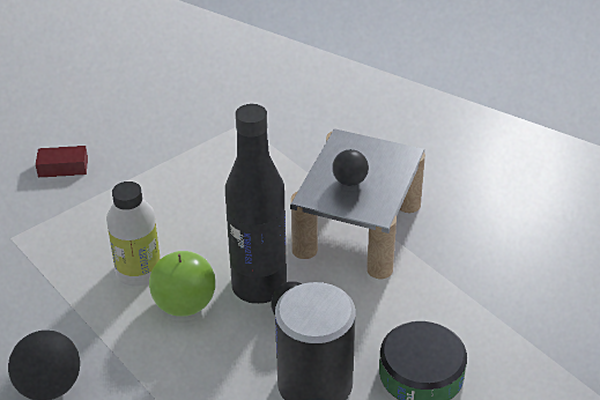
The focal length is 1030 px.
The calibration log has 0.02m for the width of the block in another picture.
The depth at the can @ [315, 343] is 0.93m.
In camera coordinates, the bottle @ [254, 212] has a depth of 1.02m.
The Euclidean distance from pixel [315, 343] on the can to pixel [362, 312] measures 0.18m.
